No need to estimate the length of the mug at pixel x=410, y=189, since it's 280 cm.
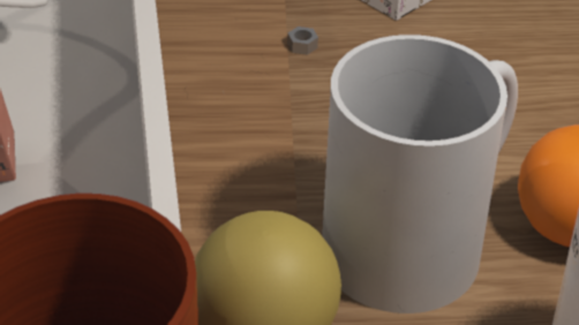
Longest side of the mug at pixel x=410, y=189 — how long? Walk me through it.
280 cm can't be right, so I'll go by the picture.
Depth ≈ 57.4 cm
Edges: (373, 307), (436, 38)
Apparent size = sqrt((436 - 373)^2 + (307 - 38)^2) = 276 px
Focal length ≈ 1220 px
Actual size = depth * apparent size / focal length = 57.4 * 276 / 1220 = 13.0 cm
